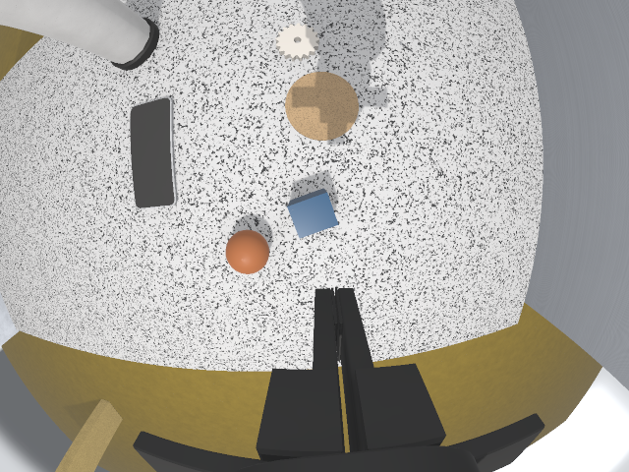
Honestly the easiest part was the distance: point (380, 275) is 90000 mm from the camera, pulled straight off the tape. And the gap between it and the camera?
About 362 mm, going by the photo. Is 90000 mm a typo?
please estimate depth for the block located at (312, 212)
about 280 mm
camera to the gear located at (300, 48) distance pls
about 262 mm
